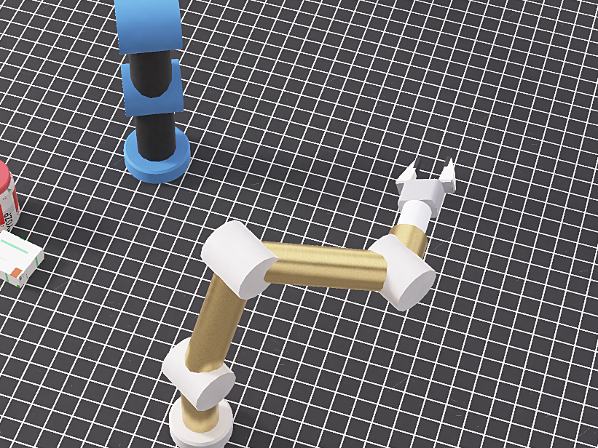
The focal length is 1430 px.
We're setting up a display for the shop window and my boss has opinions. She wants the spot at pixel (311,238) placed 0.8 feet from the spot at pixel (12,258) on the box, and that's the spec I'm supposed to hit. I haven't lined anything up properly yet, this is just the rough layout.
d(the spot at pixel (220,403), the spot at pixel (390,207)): 1.6 feet
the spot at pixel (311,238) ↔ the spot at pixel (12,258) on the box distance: 1.7 feet
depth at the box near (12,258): 7.7 feet
